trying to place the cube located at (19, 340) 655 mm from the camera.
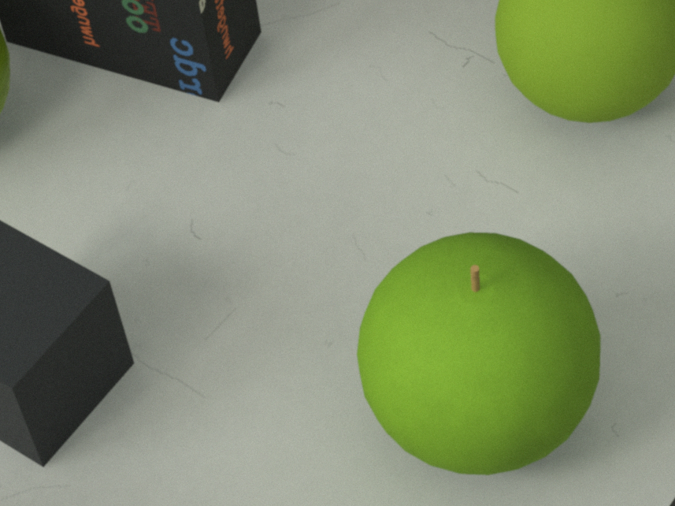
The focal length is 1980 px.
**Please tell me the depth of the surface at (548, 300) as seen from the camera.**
I'd say 590 mm.

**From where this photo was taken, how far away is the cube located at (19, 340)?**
Roughly 618 mm.

